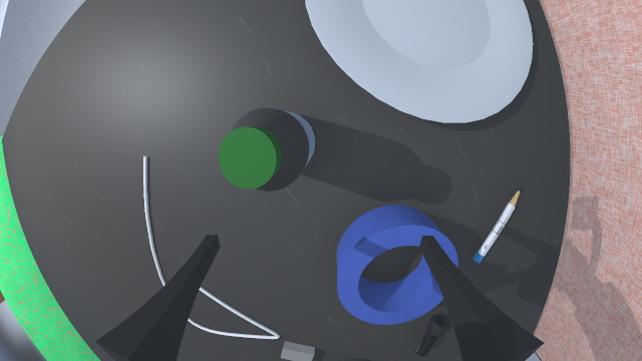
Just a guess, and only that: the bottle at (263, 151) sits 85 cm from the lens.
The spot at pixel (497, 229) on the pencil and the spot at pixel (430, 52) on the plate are 20 cm apart.
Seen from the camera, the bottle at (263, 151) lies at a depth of 11 cm.
